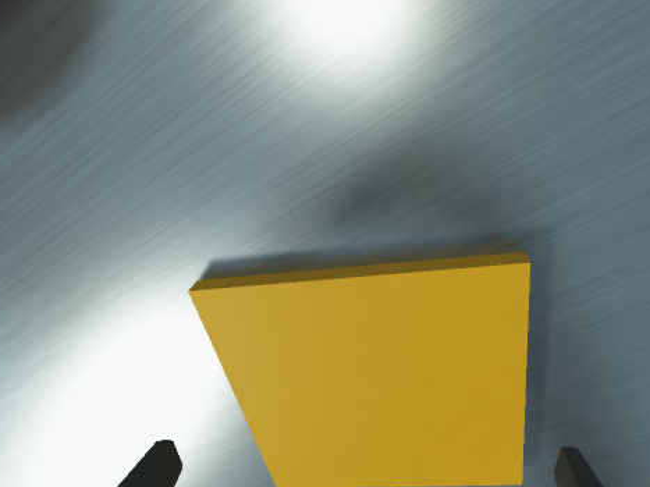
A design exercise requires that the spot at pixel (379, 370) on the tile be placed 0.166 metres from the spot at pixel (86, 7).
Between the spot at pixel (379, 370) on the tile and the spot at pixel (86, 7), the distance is 0.129 metres.
